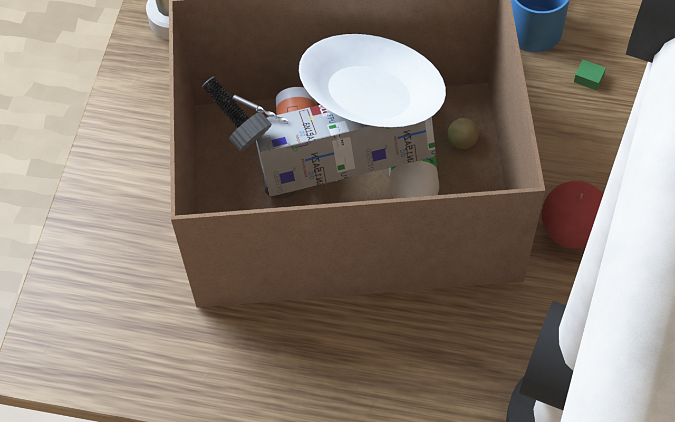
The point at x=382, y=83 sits 1.5 m from the camera.
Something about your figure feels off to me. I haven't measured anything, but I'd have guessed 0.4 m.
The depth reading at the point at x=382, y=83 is 1.5 m.
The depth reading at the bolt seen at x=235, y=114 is 1.4 m.
